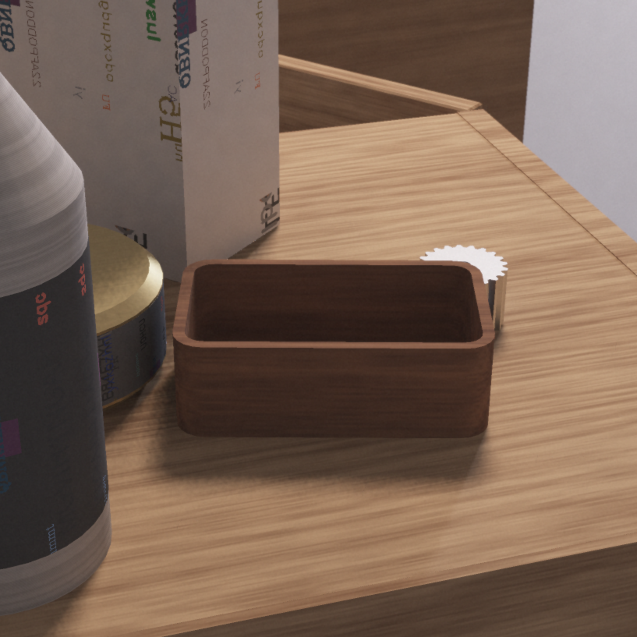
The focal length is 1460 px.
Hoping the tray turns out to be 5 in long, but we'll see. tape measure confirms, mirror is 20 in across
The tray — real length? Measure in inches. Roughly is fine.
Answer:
Maybe 4 in.
